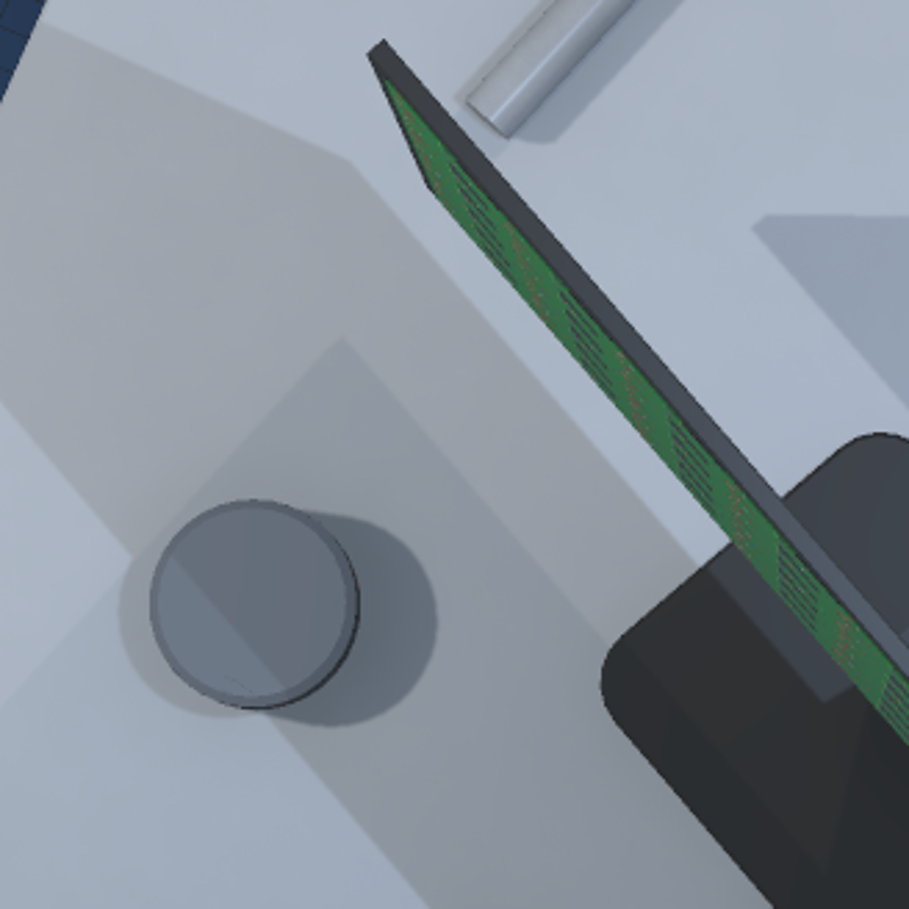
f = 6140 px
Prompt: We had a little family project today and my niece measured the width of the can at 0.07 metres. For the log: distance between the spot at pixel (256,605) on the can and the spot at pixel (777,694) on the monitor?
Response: It comes to 0.18 metres.

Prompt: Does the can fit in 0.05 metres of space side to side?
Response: No.

